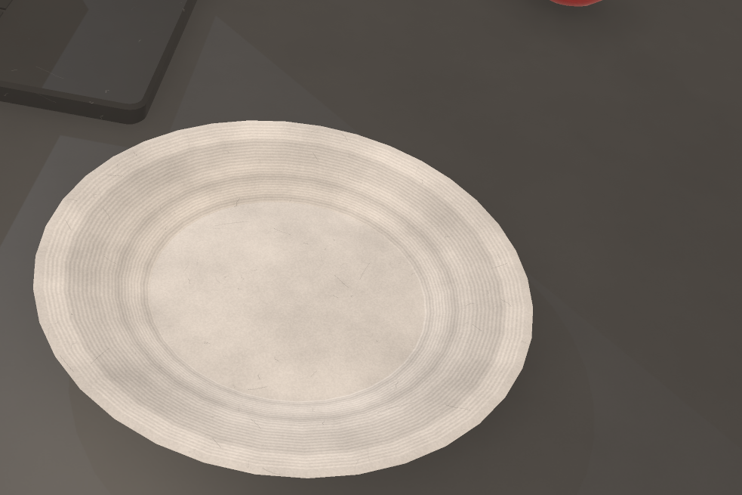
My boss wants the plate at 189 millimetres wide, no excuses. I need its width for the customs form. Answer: about 193 millimetres
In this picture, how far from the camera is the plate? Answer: about 408 millimetres
